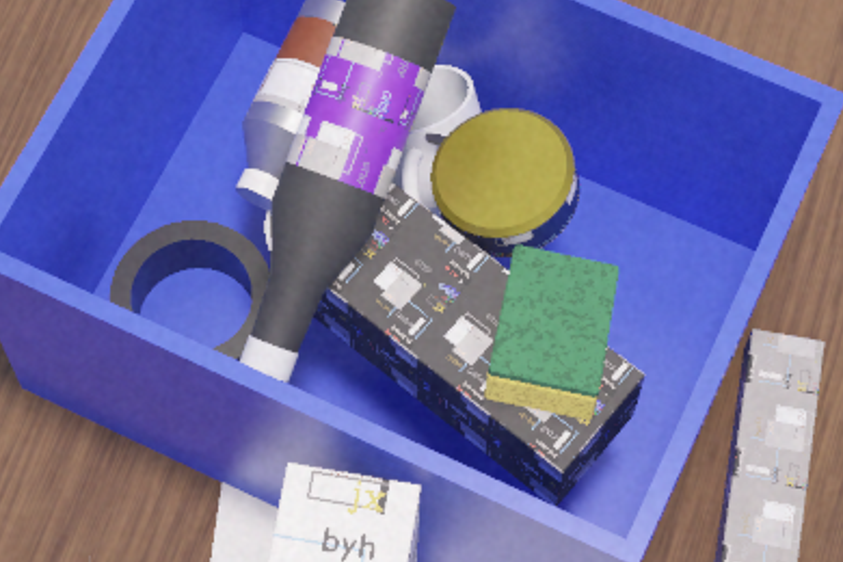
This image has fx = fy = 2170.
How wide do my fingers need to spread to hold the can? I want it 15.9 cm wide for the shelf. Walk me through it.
Depth ≈ 125.8 cm
Endpoints: (435, 202), (574, 162)
Apparent size = √((574 − 435)² + (202 − 162)²) = 145 px
Physical size = depth × apparent size ÷ focal length = 125.8 × 145 ÷ 2170 = 8.4 cm
